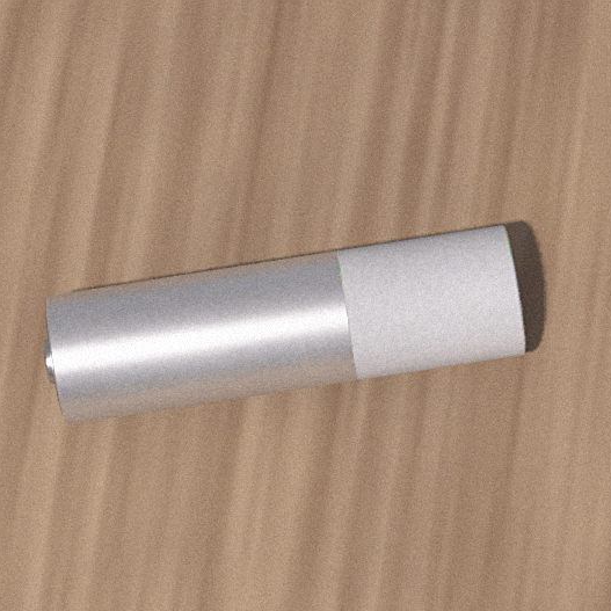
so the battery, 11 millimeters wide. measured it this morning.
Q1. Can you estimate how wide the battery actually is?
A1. 11 millimeters

